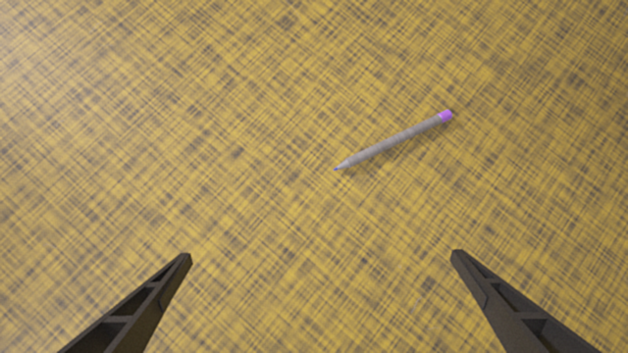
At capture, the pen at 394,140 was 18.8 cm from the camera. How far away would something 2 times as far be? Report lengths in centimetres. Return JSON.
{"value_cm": 37.6}
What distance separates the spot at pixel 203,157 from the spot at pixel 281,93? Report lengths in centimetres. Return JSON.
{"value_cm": 7.1}
